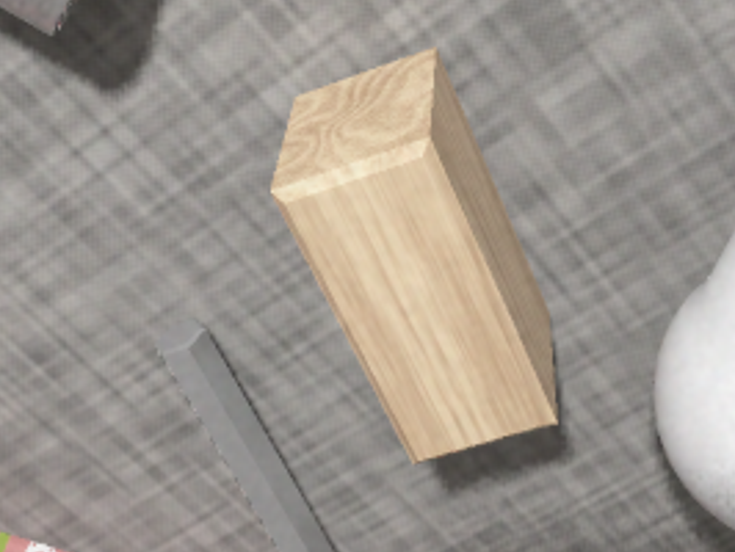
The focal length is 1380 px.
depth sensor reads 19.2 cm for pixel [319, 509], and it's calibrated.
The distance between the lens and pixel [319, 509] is 19.2 cm.
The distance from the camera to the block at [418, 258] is 14 cm.
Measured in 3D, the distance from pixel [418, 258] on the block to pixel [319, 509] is 6.3 cm.
